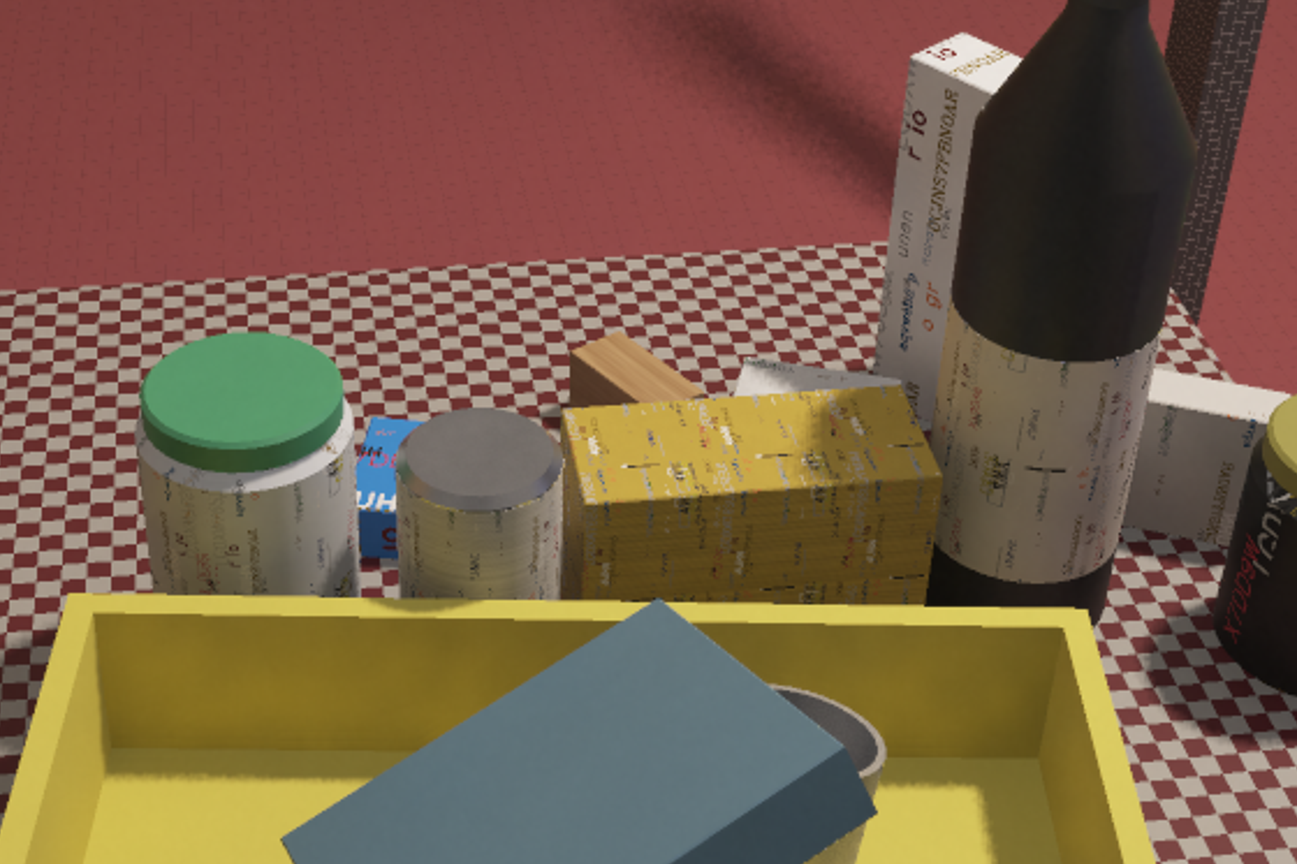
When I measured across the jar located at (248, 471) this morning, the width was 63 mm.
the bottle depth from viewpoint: 675 mm
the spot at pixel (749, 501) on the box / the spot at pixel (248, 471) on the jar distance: 153 mm
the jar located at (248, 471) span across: 63 mm
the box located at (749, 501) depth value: 699 mm
